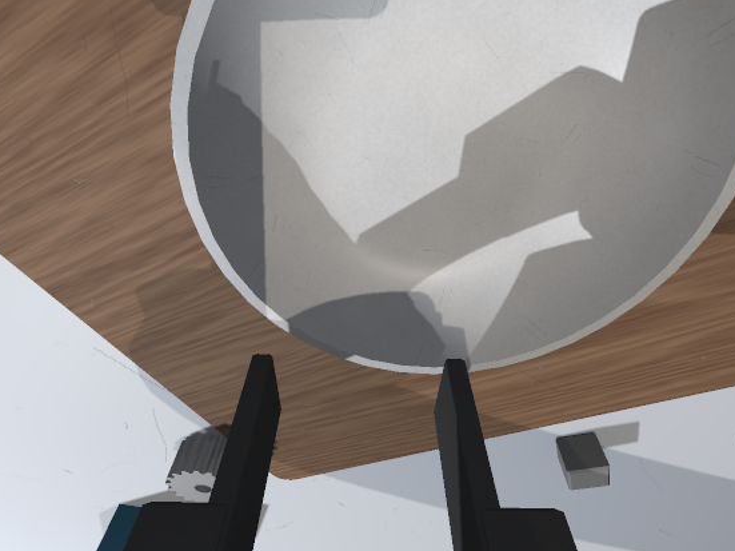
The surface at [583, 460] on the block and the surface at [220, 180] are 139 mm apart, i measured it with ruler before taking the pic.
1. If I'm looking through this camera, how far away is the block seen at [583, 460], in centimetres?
13.3 cm
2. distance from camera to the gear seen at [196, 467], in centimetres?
13.6 cm
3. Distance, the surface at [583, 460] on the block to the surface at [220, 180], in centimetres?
13.9 cm
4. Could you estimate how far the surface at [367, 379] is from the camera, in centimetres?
12.5 cm
